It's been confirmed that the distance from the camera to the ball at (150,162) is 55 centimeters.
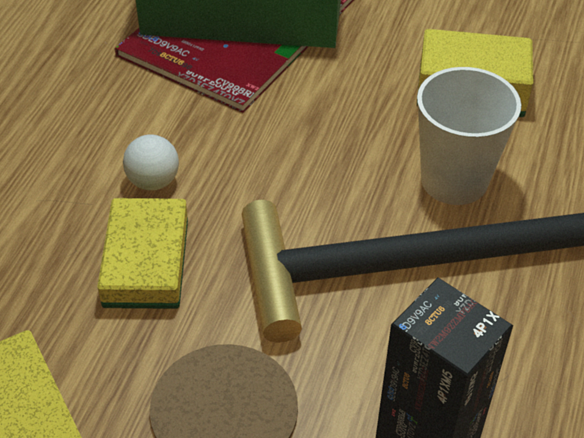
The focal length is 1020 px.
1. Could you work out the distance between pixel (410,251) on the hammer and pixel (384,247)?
1.3 centimeters
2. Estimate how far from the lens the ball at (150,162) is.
55 centimeters
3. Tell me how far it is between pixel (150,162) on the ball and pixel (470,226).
17.3 centimeters
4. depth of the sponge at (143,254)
51.9 centimeters
